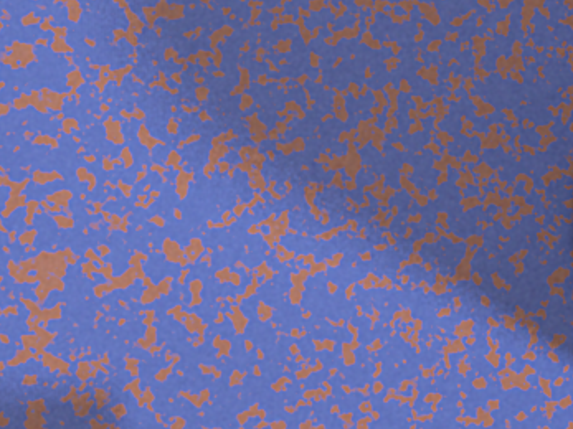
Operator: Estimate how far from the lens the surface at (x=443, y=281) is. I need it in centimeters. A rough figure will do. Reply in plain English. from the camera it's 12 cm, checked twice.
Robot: The camera is separated from the surface at (x=443, y=281) by 12 cm.
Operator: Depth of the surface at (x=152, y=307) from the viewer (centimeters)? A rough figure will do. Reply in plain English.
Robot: The distance between the lens and the surface at (x=152, y=307) is 12 cm.
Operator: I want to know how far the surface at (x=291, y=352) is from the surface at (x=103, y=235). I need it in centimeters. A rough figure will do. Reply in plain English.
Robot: The Euclidean distance from the surface at (x=291, y=352) to the surface at (x=103, y=235) measures 3 cm.
